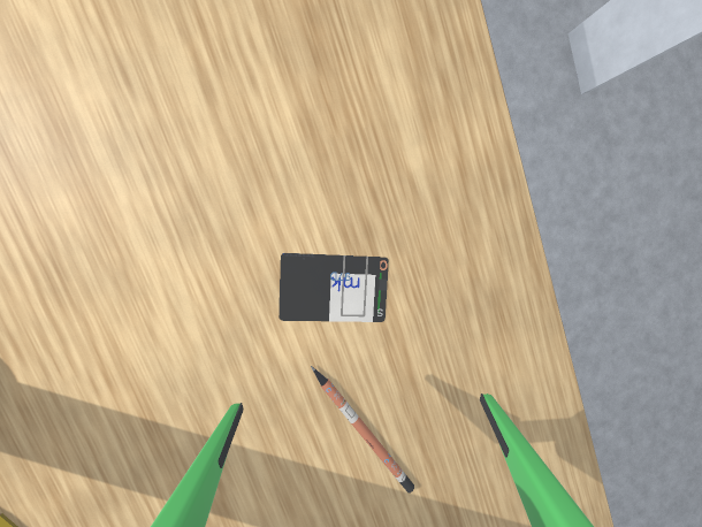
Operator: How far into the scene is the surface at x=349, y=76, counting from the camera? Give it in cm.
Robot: around 22.8 centimetres
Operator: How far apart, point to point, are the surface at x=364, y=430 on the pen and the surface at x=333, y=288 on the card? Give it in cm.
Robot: around 12.1 centimetres
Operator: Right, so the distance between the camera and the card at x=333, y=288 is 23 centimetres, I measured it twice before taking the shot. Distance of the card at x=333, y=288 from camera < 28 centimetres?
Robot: yes
